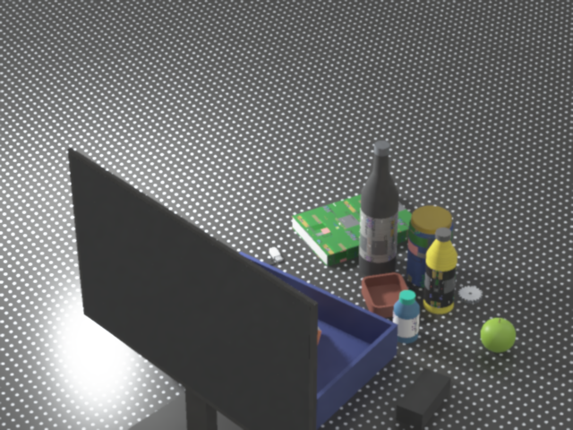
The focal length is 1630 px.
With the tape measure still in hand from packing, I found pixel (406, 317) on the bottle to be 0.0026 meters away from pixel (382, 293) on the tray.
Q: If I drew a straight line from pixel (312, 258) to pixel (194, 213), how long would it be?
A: 0.3 meters.
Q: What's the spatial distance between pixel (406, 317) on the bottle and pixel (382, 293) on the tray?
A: That 0.0026 meters doesn't fit this picture. I'd estimate 0.17 meters.
